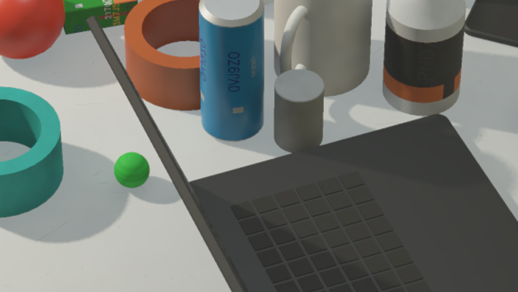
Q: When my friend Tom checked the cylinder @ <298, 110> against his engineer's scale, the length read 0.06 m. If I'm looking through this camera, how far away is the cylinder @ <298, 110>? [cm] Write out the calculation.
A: Real size = 6.0 cm (given)
Endpoints: (298, 151), (299, 69)
Apparent size = √((299 − 298)² + (151 − 69)²) = 82 px
Focal length ≈ 2480 px
Distance from the camera = focal length × real size / apparent size = 2480 × 6.0 / 82 = 181.5 cm
